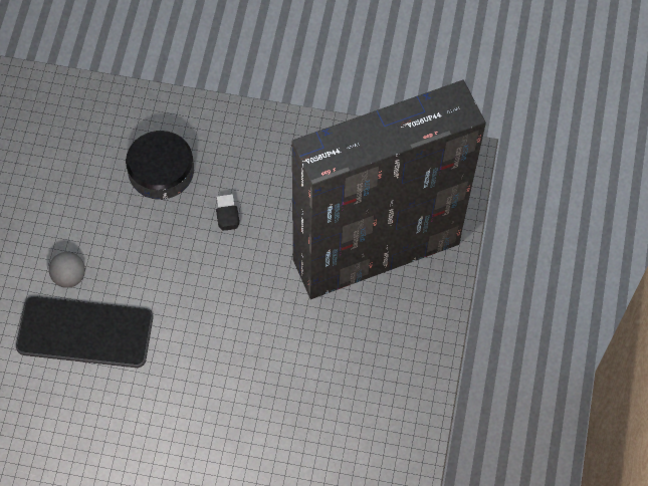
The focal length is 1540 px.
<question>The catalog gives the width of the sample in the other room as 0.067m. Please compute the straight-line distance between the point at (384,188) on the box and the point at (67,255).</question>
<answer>approximately 0.42m</answer>
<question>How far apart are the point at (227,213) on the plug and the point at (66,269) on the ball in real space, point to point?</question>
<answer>approximately 0.21m</answer>
